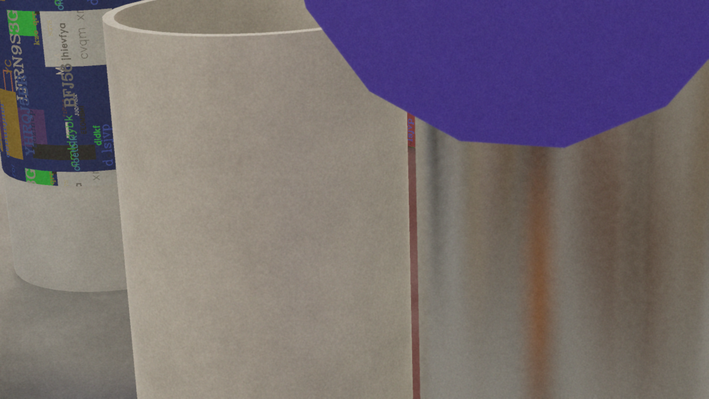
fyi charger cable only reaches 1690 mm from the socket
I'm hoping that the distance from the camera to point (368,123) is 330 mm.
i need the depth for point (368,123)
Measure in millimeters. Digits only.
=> 323
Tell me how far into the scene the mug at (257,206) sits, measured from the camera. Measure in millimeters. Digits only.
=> 316
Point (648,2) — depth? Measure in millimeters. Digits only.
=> 157
